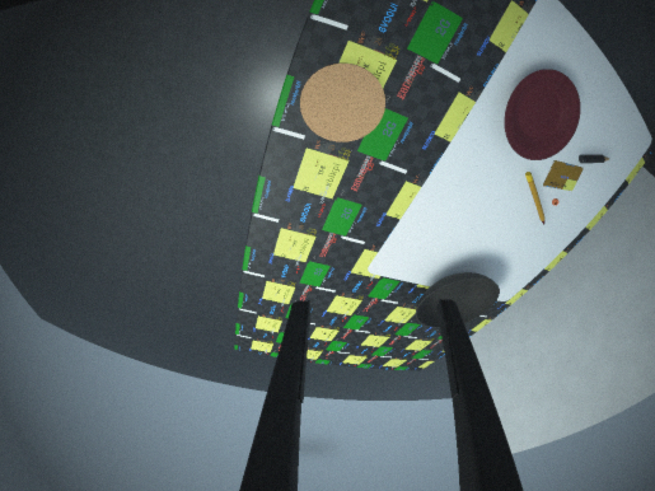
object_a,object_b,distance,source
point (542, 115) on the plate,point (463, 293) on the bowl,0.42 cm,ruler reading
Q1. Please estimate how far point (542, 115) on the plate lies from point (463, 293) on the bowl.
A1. That 0.42 cm doesn't fit this picture. I'd estimate 0.425 m.

